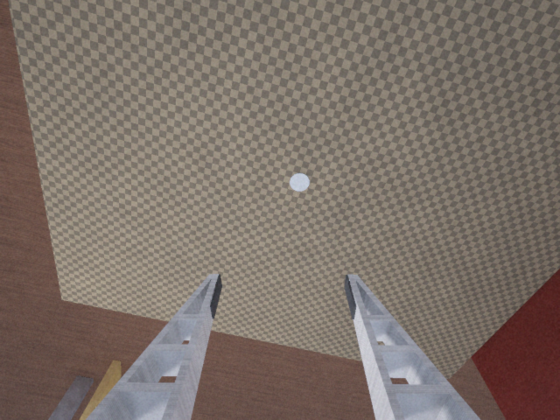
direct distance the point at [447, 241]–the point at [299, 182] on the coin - 23.2 cm.
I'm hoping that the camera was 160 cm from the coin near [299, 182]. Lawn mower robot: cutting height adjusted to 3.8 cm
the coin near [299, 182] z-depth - 37.5 cm.
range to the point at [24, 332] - 195.8 cm.
